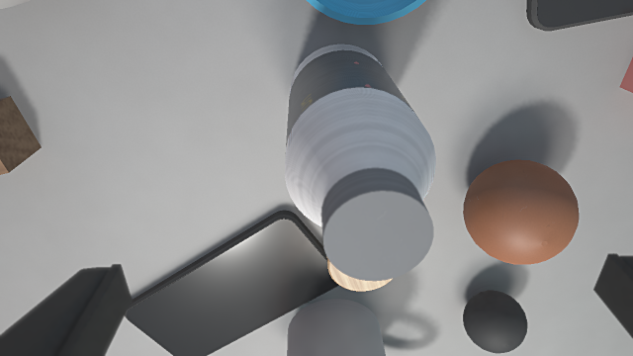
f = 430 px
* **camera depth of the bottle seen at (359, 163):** 5 inches
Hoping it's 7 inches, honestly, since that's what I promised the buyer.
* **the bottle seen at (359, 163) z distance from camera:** 5 inches
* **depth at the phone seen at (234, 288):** 11 inches
